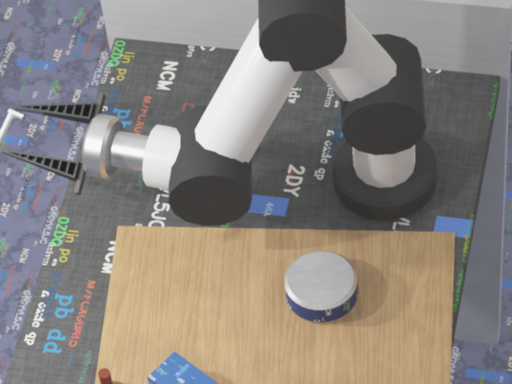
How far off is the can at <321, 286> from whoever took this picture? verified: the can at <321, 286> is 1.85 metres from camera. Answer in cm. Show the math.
Depth = 185.0 cm (as stated)
No estimate is needed, so the answer is 185.0 cm.
